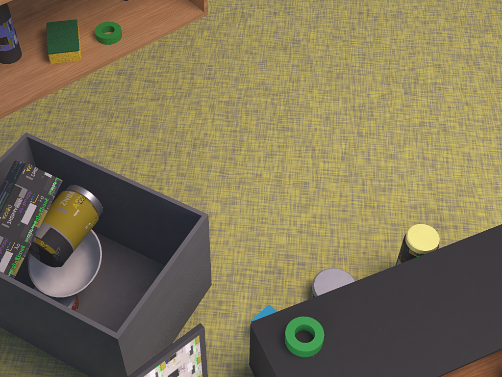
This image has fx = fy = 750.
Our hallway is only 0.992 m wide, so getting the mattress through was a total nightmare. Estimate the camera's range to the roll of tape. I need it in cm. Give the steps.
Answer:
True span ~ 6.0 cm
Opposite edges: (285, 336), (323, 336)
Span in pixels = 323 - 285 = 38 px
Depth = focal length * true span / span in pixels = 750 * 6.0 / 38 = 118.4 cm
